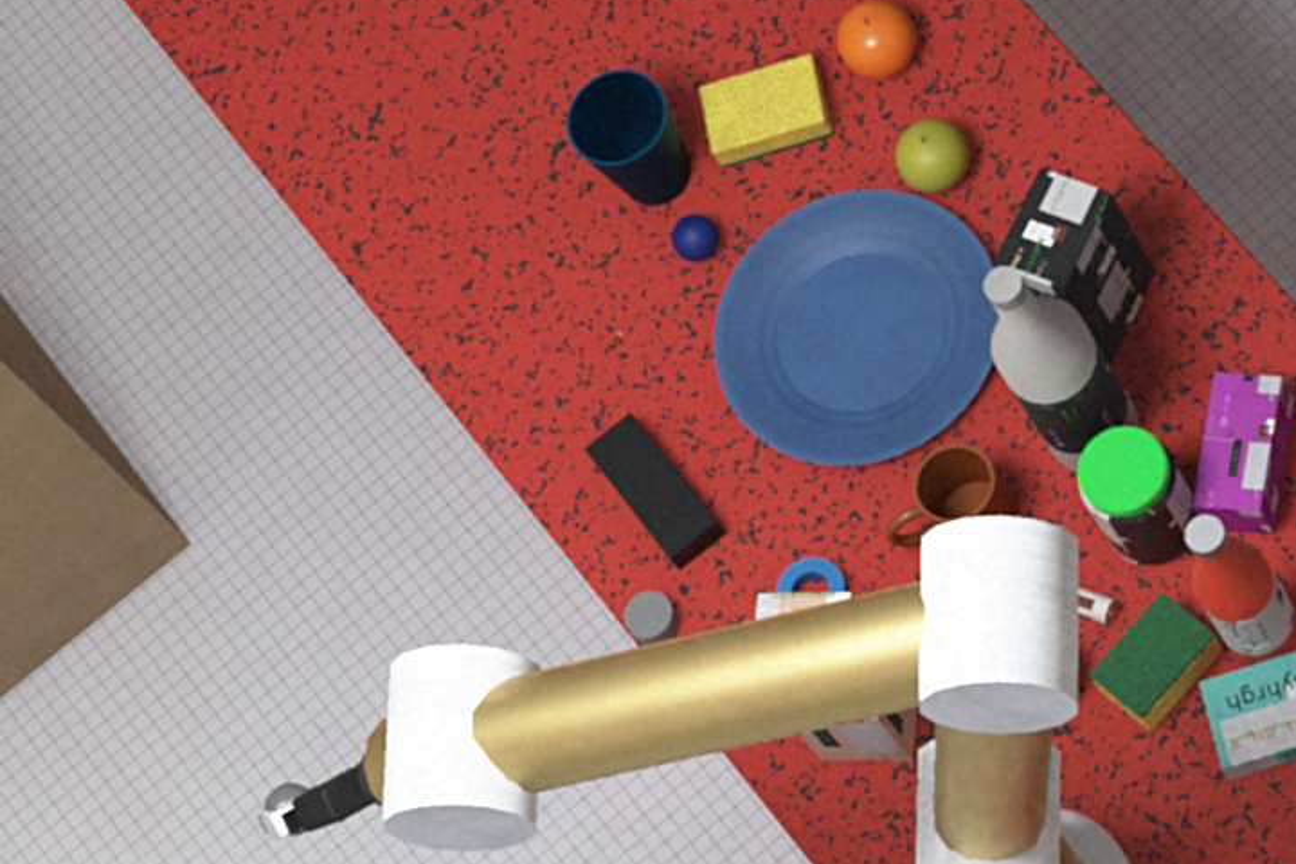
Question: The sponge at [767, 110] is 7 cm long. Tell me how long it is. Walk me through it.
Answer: Physical size ~ 7.0 cm (as stated)
Answer: 7.0 cm
